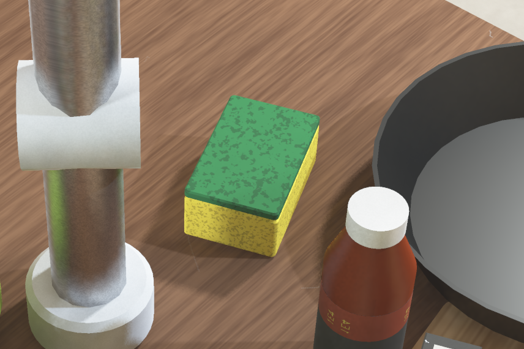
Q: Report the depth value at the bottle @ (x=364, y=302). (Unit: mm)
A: around 780 millimeters
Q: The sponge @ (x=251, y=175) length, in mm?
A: around 96 millimeters
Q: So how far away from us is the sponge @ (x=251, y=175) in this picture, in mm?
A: around 914 millimeters
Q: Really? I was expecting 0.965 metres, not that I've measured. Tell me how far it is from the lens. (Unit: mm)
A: around 914 millimeters
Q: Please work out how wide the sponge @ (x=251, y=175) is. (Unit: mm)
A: around 65 millimeters
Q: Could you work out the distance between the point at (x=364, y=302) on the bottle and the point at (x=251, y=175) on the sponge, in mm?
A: around 158 millimeters
